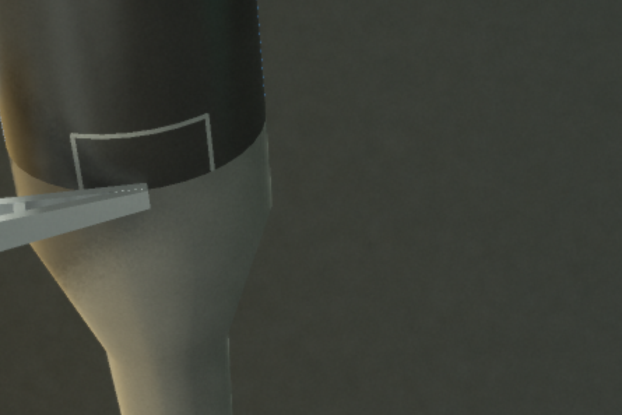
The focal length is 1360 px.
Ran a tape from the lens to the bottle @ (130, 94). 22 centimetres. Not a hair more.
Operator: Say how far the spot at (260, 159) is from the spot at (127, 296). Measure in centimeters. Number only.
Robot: 3.5
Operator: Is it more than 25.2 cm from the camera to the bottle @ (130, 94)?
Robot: no
